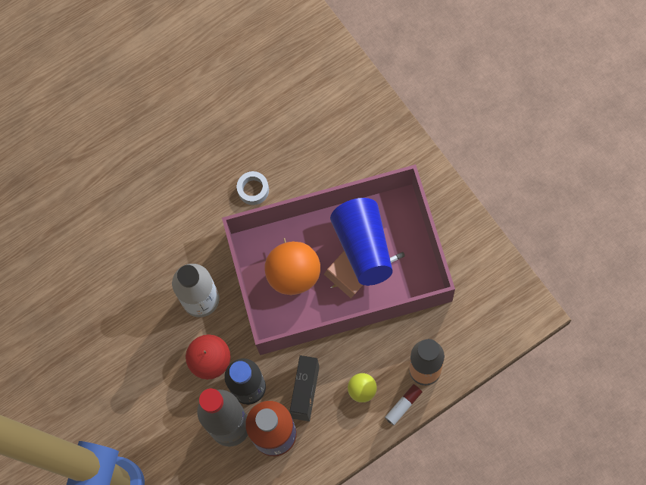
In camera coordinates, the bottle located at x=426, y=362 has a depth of 1.8 metres.
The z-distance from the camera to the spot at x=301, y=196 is 1.9 metres.
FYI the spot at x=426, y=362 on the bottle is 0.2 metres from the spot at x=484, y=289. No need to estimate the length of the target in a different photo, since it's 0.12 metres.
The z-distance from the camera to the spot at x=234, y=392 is 1.8 metres.
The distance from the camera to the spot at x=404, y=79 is 3 metres.
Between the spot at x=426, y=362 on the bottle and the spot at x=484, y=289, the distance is 0.2 metres.
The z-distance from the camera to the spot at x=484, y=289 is 1.9 metres.
